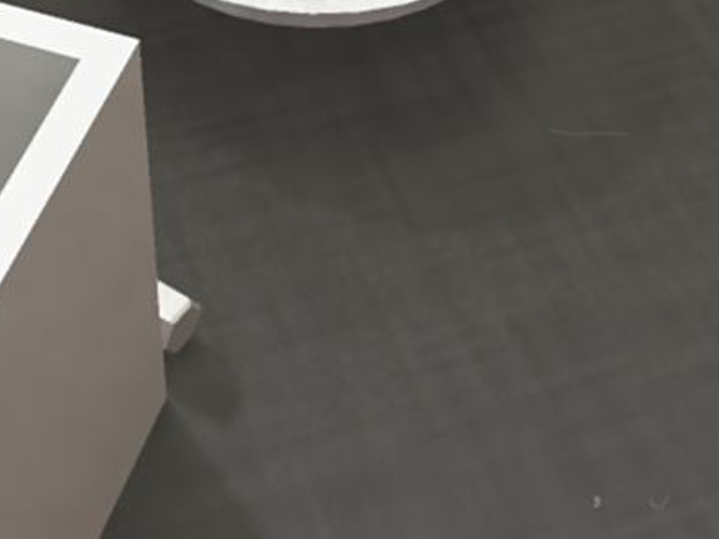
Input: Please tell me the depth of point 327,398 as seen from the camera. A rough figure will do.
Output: About 28 cm
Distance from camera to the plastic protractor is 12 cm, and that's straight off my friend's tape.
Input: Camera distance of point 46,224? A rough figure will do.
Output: About 21 cm
